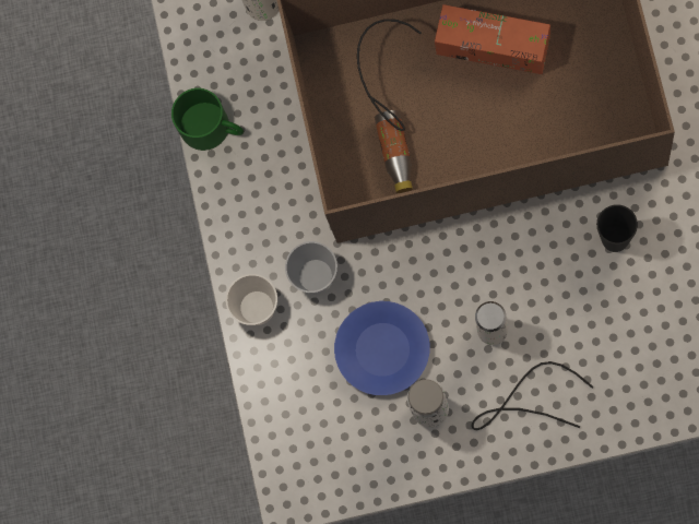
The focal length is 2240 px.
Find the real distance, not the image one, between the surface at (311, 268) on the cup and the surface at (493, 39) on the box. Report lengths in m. about 0.51m
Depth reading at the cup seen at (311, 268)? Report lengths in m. about 3.96m
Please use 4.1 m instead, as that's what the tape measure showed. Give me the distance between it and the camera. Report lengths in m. 4.1m
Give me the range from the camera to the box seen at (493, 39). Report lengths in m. about 4.08m
